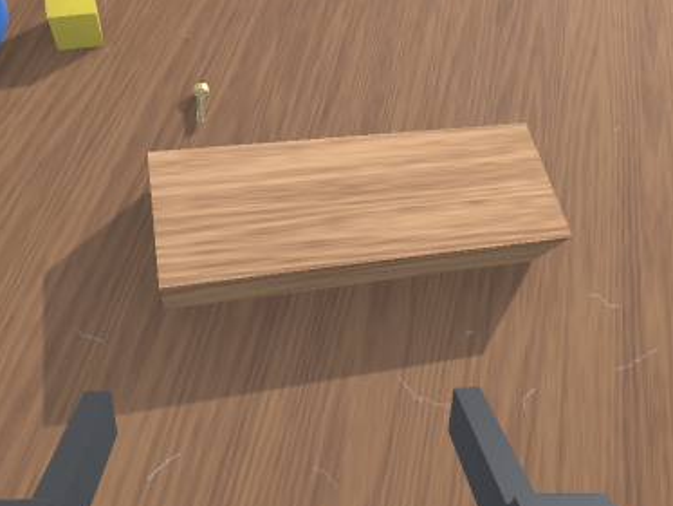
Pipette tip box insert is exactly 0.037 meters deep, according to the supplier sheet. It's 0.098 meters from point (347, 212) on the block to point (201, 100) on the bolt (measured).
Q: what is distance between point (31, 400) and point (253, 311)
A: approx. 0.093 meters
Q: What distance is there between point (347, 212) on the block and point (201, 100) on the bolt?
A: 0.098 meters
